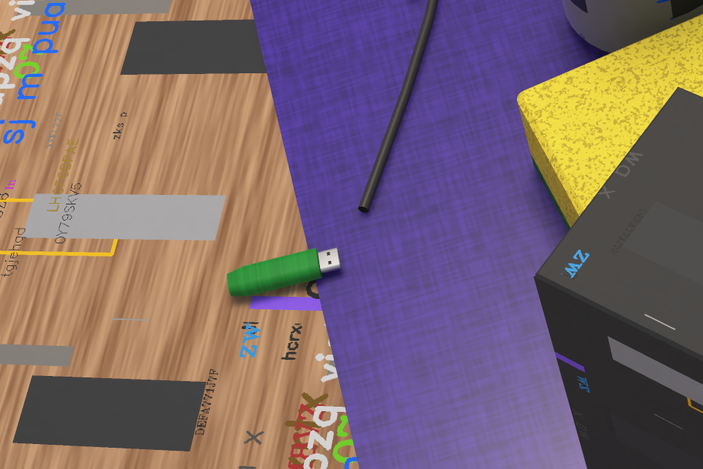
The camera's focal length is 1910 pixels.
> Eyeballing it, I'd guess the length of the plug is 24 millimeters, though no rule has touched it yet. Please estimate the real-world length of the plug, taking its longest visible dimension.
38 millimeters
